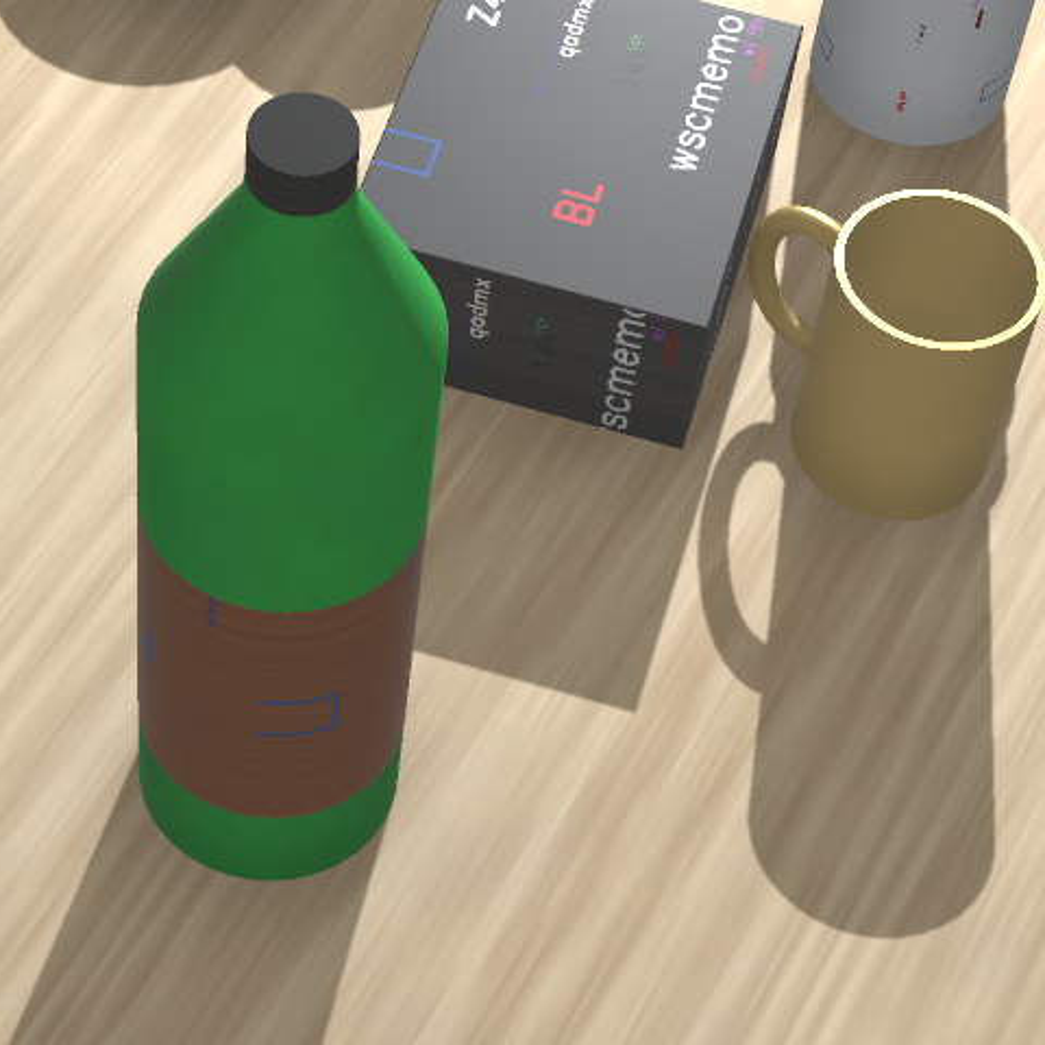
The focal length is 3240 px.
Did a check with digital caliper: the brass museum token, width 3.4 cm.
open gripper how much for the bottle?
Approx. 8.5 cm.

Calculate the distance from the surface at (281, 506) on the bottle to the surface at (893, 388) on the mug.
Approx. 29.9 cm.

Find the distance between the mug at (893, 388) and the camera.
Approx. 111.9 cm.

